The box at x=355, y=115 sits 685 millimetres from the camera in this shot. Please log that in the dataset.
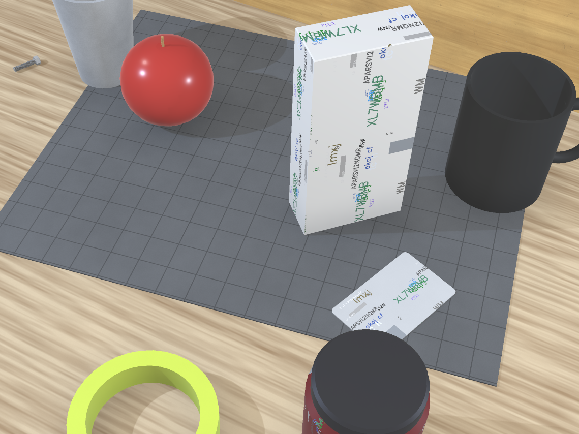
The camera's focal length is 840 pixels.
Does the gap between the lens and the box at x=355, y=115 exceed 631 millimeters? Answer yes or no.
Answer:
yes
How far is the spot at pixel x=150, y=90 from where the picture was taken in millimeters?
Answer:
813 millimeters from the camera.
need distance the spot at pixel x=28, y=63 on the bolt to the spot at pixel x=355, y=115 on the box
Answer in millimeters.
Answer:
I get 431 millimeters.
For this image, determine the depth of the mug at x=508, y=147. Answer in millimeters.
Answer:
Depth: 742 millimeters.
